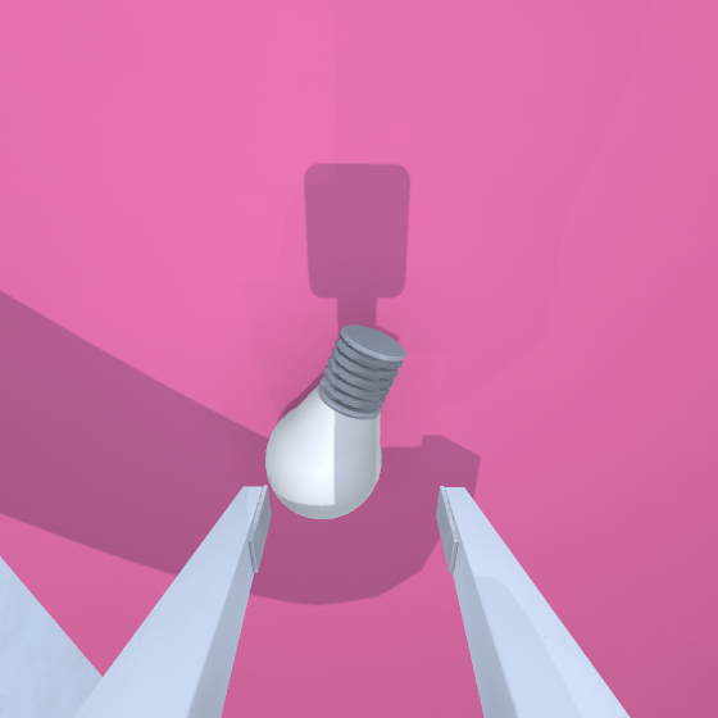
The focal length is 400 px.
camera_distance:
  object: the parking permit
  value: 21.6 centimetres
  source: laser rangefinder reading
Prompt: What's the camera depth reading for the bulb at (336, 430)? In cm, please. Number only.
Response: 14.1

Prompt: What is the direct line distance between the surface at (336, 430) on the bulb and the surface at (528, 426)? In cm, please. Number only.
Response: 10.5

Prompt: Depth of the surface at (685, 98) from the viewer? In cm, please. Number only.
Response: 13.8

